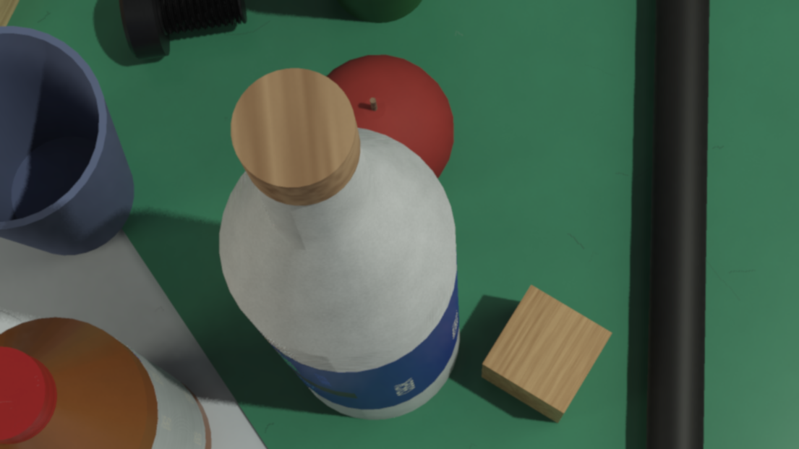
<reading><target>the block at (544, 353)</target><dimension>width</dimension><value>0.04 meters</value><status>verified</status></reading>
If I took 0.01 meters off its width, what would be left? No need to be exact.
0.03 meters

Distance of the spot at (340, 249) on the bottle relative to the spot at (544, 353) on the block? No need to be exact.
about 0.21 meters

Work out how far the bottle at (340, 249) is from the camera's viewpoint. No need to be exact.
about 0.4 meters

